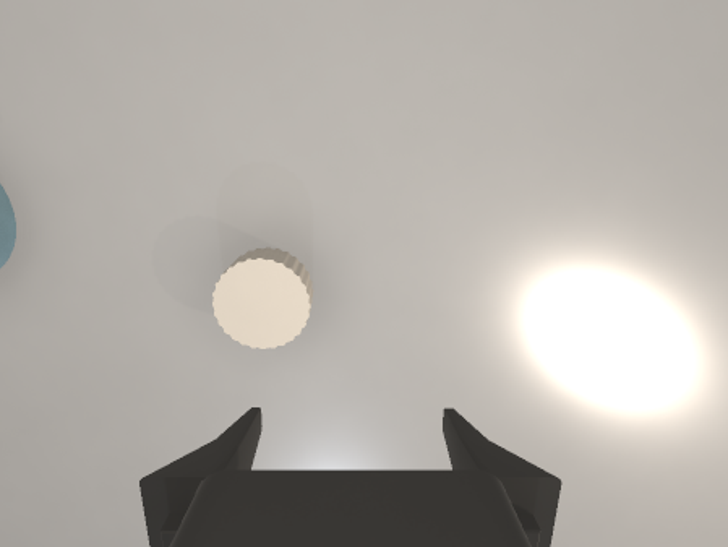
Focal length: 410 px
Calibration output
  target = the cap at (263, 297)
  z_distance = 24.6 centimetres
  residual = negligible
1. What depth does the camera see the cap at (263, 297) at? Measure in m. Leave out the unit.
0.246
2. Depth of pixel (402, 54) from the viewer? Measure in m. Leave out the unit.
0.24
